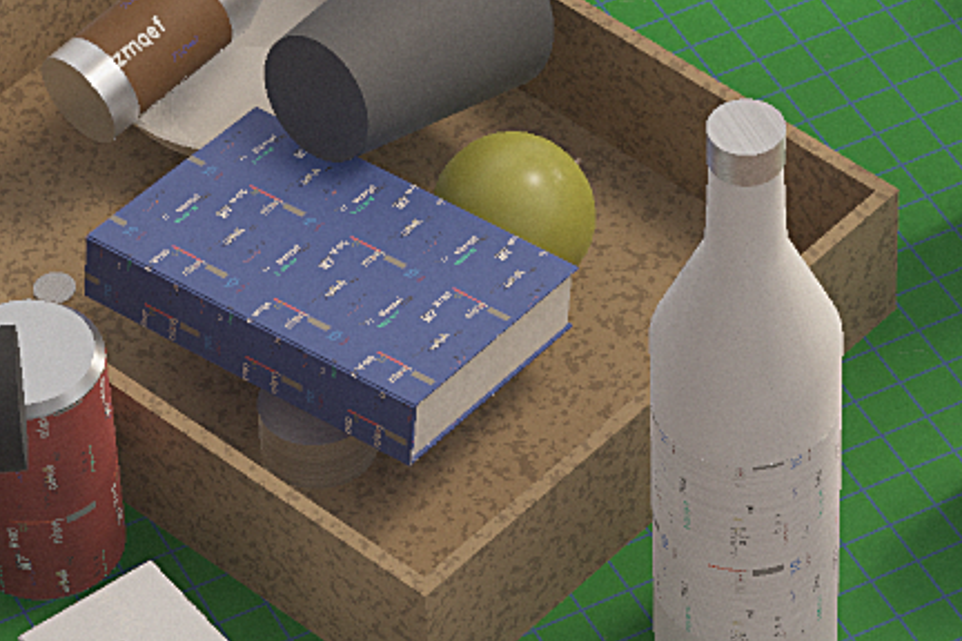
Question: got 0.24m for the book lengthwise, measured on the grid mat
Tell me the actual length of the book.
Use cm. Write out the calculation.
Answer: True size ≈ 24.0 cm (as stated)
So the length is 24.0 cm.
